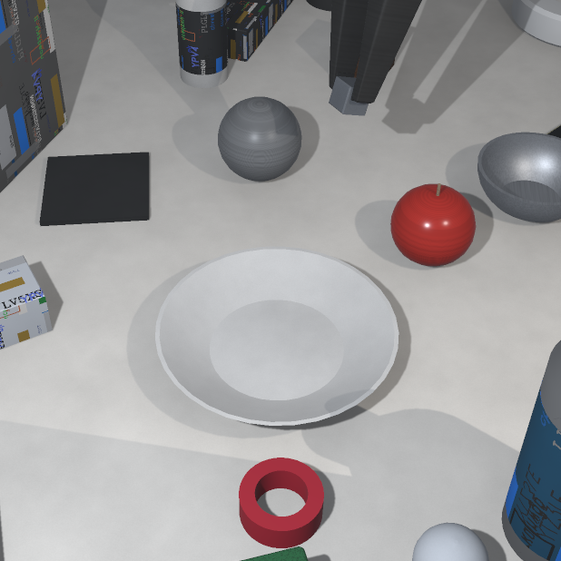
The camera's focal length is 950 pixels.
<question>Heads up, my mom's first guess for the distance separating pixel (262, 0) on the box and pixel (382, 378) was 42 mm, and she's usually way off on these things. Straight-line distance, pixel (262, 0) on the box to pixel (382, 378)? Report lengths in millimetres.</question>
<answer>507</answer>
